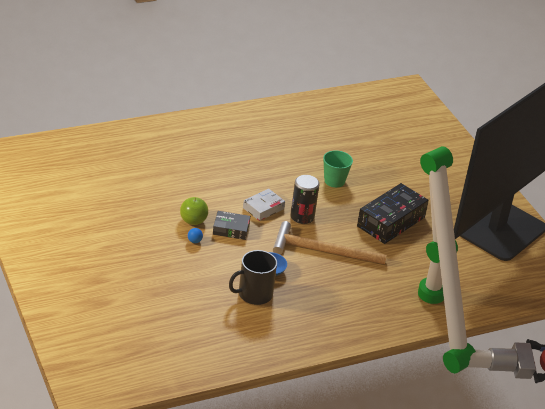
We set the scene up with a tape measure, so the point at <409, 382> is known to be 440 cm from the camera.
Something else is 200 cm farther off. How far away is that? 640 cm
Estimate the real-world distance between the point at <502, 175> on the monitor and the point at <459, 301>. approximately 47 cm
